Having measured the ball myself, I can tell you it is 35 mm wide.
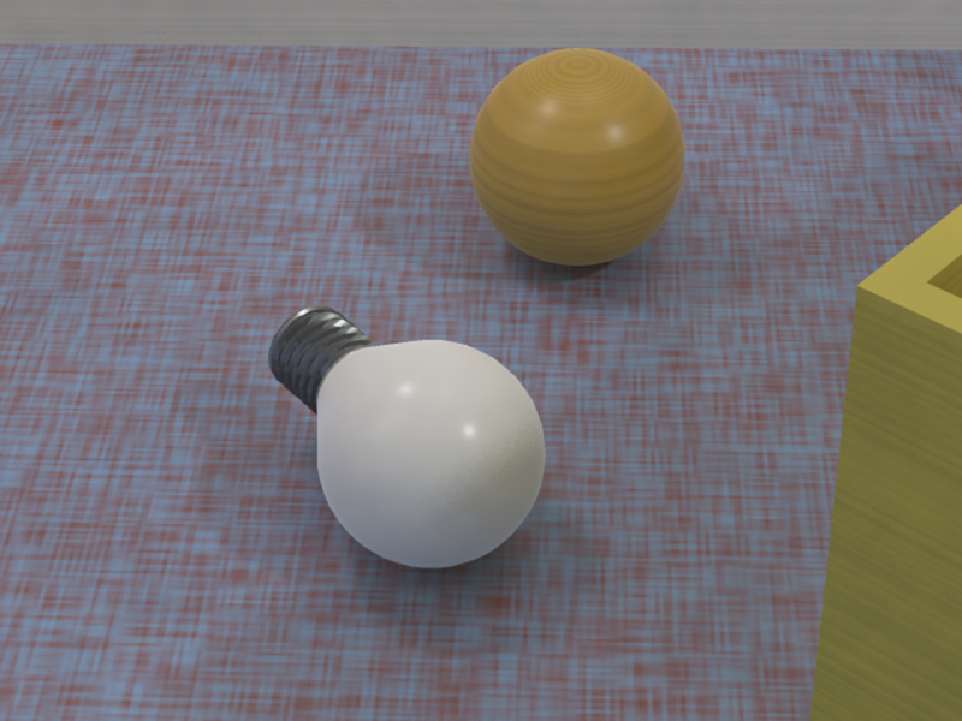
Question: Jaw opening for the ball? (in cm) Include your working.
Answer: Physical size ~ 3.5 cm (given)
So the width is 3.5 cm.
